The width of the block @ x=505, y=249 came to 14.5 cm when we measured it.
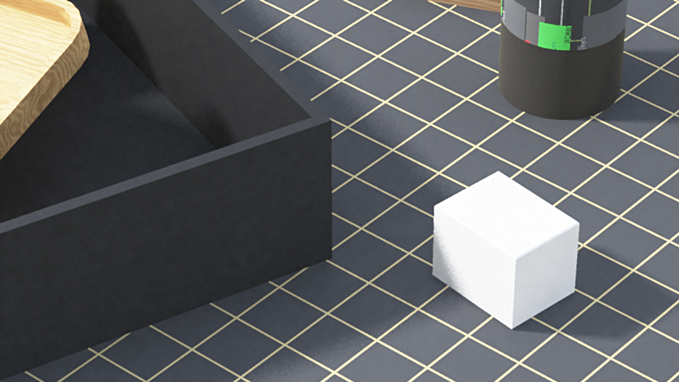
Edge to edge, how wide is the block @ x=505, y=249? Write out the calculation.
Physical size = 14.5 cm (your figure)
So the width is 14.5 cm.
